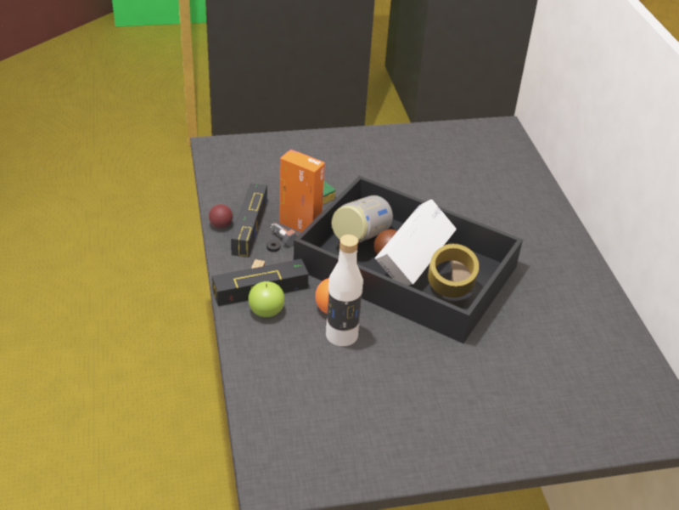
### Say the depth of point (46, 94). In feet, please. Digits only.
12.2

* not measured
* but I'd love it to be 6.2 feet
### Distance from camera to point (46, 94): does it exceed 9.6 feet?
yes

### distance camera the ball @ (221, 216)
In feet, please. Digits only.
6.3

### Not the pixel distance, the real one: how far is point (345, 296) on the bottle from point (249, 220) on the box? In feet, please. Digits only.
1.2

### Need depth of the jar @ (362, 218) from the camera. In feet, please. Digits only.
6

